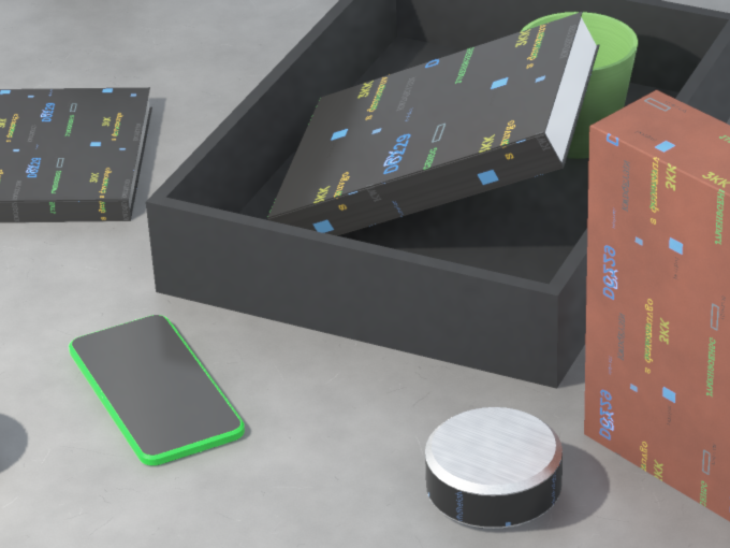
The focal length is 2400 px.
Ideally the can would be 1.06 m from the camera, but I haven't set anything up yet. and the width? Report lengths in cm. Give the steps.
Distance ~ 147.2 cm
Endpoints: (425, 467), (561, 467)
Size in the image = 561 - 425 = 136 px
True size = distance * size in the image / focal length = 147.2 * 136 / 2400 = 8.3 cm
